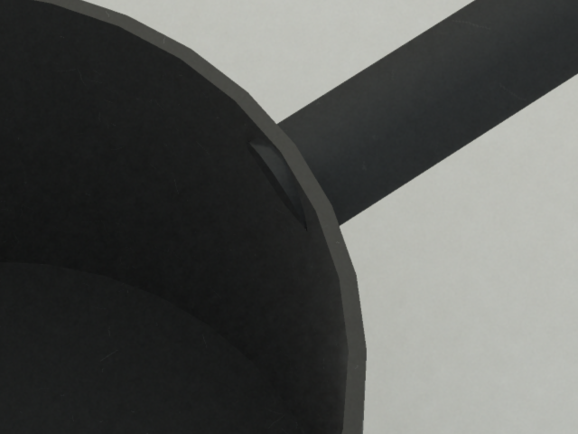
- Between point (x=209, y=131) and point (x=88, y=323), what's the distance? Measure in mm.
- ~82 millimeters
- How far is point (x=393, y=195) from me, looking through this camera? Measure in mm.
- ~434 millimeters
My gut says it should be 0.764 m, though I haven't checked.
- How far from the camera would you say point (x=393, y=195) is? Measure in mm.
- ~434 millimeters
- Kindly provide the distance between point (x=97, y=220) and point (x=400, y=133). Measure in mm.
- ~98 millimeters
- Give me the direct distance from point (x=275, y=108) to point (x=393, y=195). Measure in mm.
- ~39 millimeters
